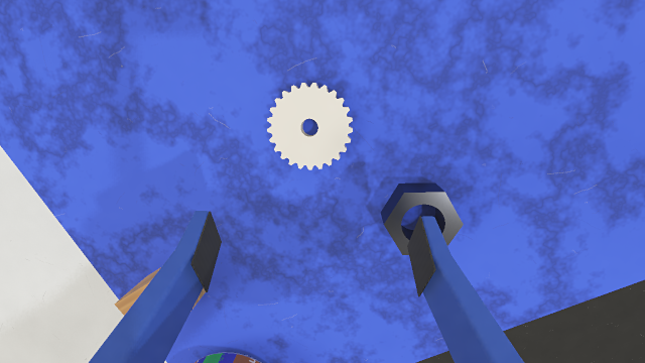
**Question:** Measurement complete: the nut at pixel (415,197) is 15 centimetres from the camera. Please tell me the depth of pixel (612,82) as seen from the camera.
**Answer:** roughly 14.6 centimetres

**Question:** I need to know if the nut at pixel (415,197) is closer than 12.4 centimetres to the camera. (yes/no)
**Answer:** no

